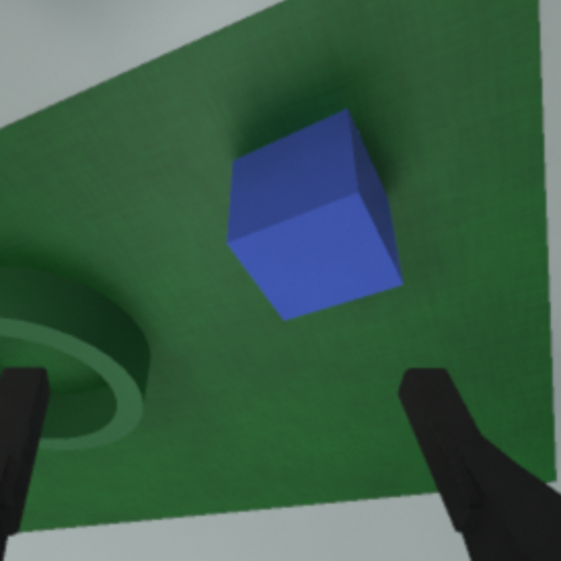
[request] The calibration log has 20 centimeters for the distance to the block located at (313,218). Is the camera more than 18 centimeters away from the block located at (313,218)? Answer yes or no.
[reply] yes
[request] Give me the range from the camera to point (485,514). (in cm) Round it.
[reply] 11 centimeters
